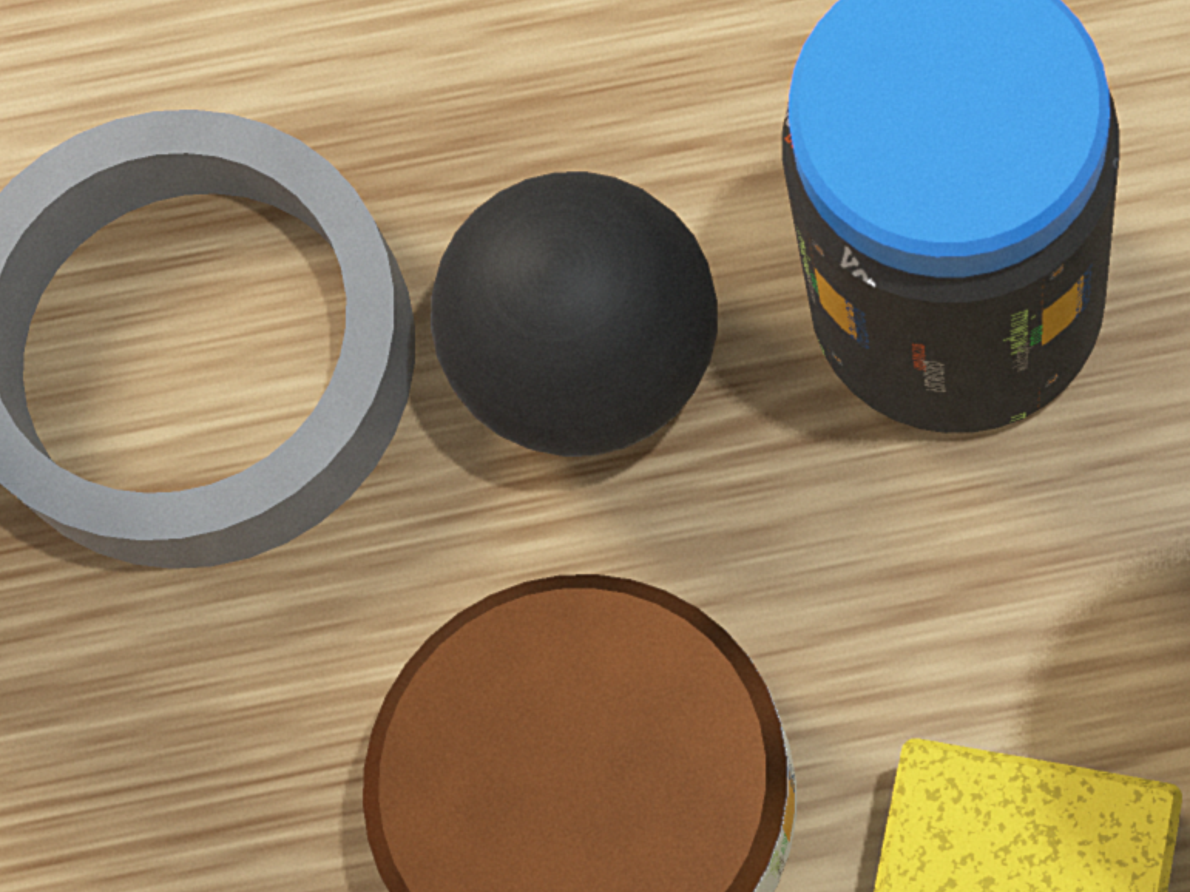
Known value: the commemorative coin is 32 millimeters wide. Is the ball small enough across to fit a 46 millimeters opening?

No.

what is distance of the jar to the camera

551 millimeters.

